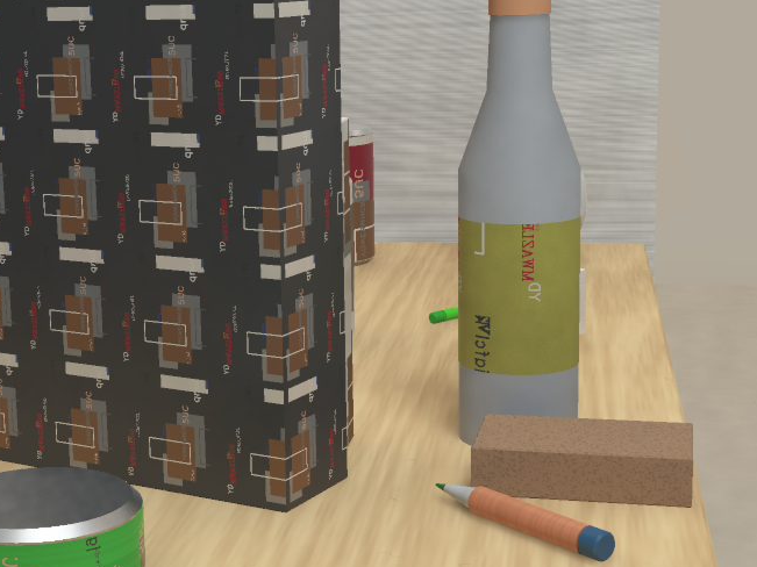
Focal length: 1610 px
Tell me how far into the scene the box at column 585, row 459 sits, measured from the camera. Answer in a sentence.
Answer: That's 72.1cm.
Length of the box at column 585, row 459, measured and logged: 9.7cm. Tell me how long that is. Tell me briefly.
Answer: 9.7cm, going by the figure you gave.
